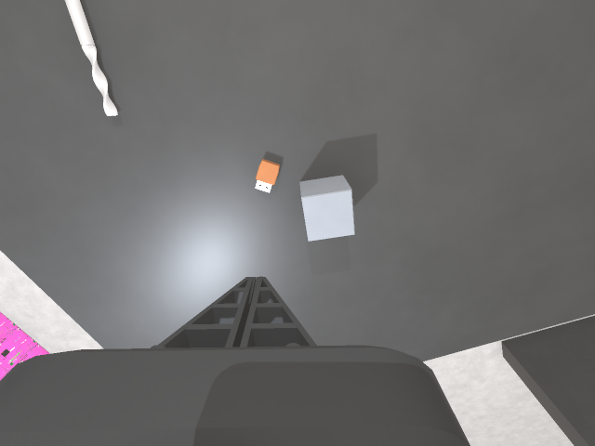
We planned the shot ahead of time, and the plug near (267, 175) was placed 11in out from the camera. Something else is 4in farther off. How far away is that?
15in.

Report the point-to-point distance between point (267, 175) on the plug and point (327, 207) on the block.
2.9in.

